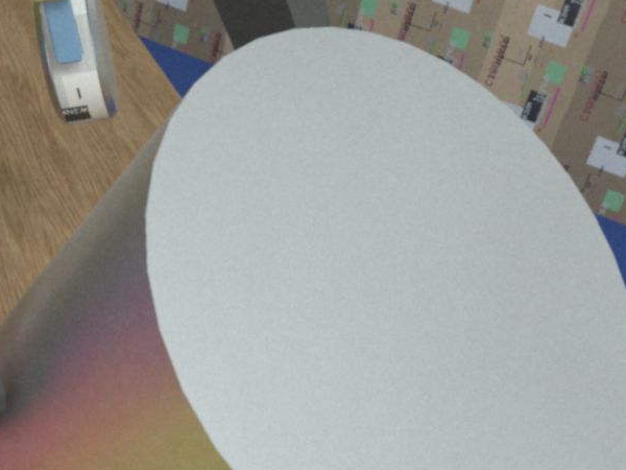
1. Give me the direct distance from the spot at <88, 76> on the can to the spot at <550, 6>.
Close to 2840 millimetres.
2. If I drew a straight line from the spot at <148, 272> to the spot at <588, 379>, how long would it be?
It comes to 62 millimetres.
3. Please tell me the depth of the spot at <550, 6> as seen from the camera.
Roughly 3180 millimetres.
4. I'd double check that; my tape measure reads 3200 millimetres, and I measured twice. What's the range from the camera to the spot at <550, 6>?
3200 millimetres, going by the figure you gave.
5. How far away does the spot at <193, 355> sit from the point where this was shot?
That's 99 millimetres.
